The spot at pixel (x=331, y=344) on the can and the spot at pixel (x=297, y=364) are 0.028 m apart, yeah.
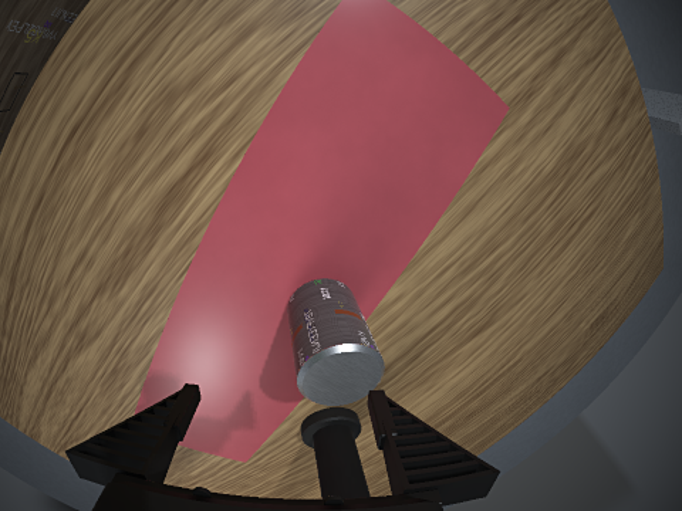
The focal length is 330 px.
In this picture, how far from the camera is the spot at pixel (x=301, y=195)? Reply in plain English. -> The depth is 0.229 m.
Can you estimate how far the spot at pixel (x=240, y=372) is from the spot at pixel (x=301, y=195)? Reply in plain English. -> Straight line: 0.178 m.
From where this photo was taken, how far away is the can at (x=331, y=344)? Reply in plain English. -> Depth: 0.189 m.
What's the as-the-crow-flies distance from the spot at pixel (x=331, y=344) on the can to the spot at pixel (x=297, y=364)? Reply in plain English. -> From what you told me, 0.028 m.
